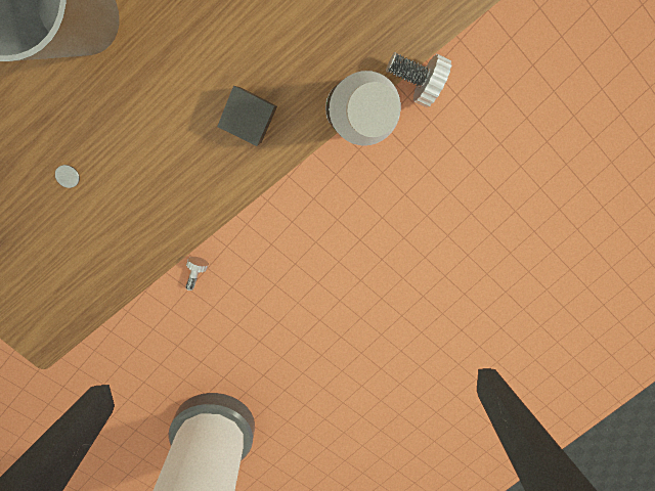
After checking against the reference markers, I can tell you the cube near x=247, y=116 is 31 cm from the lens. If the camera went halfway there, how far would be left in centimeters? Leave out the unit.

15.5

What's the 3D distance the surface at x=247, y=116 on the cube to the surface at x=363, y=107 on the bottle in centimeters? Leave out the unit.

11.8

